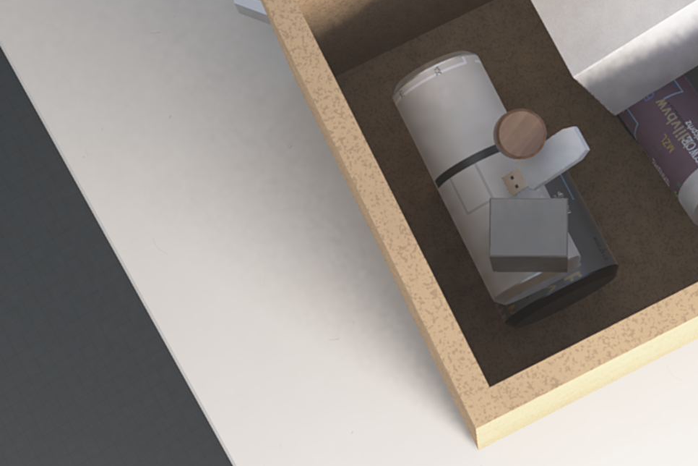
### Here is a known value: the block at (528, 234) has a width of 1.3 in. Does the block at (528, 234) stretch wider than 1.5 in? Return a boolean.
false

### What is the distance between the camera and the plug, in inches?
27 in

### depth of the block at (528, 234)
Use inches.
25.7 in

